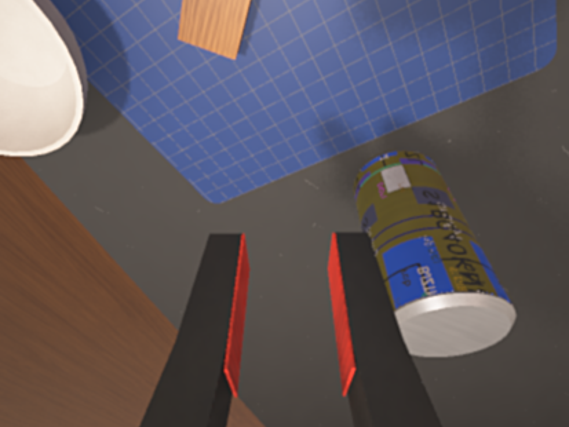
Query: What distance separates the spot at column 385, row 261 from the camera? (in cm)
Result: 18.2
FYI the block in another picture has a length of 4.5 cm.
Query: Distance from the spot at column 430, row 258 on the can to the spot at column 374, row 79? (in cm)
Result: 11.3
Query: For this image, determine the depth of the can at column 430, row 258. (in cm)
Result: 16.4
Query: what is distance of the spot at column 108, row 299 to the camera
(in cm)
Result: 181.7
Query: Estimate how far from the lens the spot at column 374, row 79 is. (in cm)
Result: 19.2
